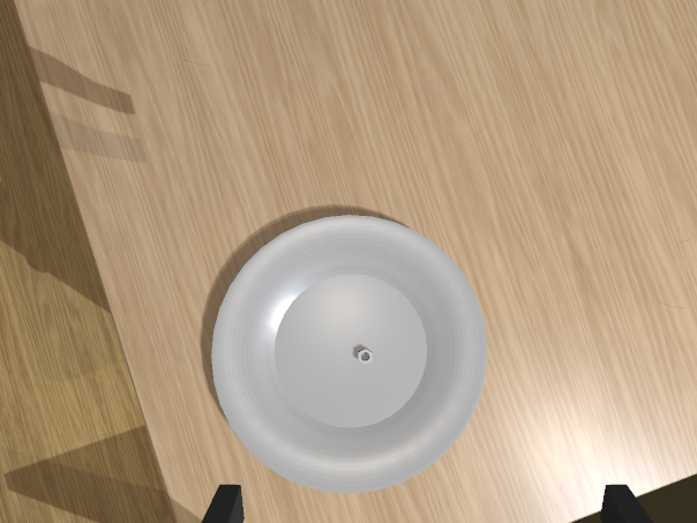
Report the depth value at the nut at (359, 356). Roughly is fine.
37cm.
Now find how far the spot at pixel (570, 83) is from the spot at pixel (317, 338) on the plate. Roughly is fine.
27cm.
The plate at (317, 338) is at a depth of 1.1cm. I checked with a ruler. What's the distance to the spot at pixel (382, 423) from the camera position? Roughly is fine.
37cm.
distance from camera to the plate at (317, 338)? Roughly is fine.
I think there's been a mix-up: it looks like 37cm, not 1.1cm.
